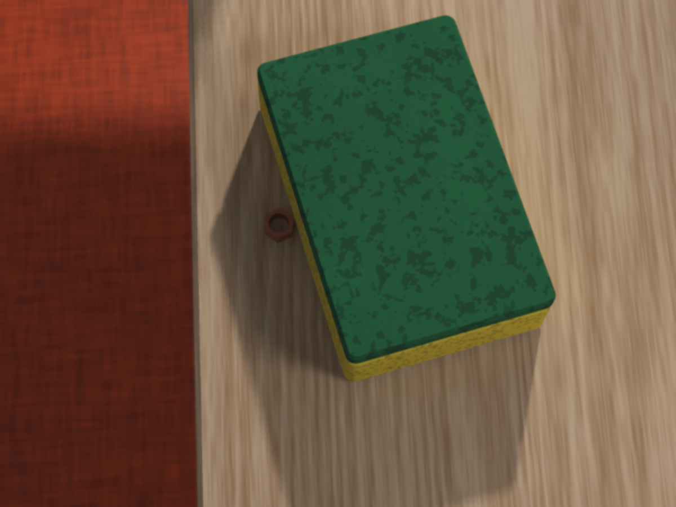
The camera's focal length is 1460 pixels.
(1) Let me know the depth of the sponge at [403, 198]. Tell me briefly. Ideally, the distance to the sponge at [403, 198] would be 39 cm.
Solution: 47 cm.
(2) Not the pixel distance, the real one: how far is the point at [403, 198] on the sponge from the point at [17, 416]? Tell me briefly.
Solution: Looks like 78 cm.
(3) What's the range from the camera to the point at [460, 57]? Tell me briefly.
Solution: 48 cm.
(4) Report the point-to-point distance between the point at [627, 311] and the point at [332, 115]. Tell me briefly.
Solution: They're about 12 cm apart.
